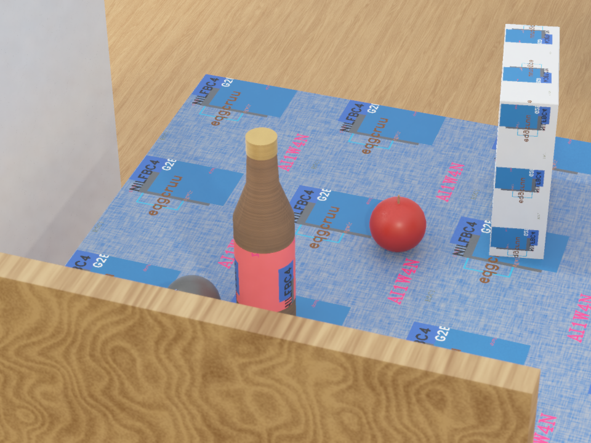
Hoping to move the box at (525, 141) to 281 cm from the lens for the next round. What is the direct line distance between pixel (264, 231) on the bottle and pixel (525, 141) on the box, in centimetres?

30 cm

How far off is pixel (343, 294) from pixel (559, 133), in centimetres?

197 cm

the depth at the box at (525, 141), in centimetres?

169 cm

